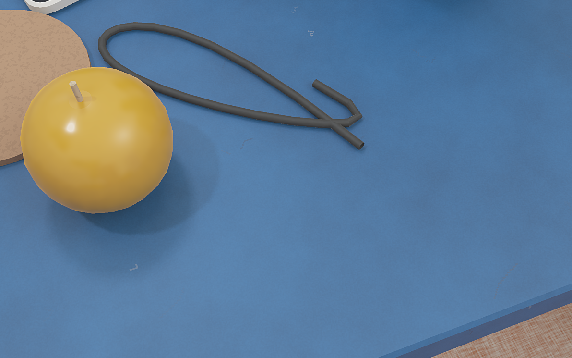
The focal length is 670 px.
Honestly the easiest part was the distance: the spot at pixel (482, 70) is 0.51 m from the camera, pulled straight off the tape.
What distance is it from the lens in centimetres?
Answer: 51
